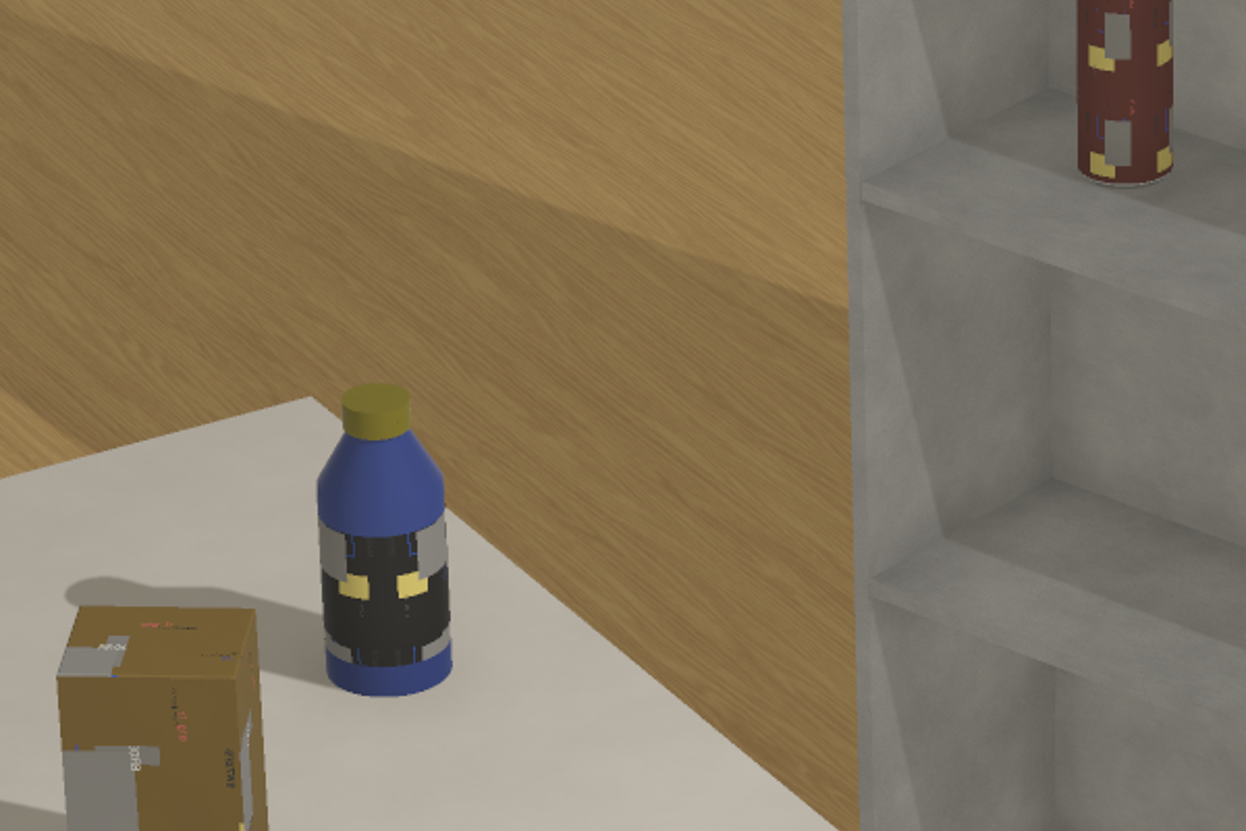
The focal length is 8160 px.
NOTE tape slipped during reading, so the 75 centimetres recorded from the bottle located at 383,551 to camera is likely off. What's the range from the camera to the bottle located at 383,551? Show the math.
True span ≈ 14.0 cm
Edges: (375, 383), (390, 696)
Span in pixels = √((390 − 375)² + (696 − 383)²) = 313 px
Distance = focal length × true span / span in pixels = 8160 × 14.0 / 313 = 365.0 cm
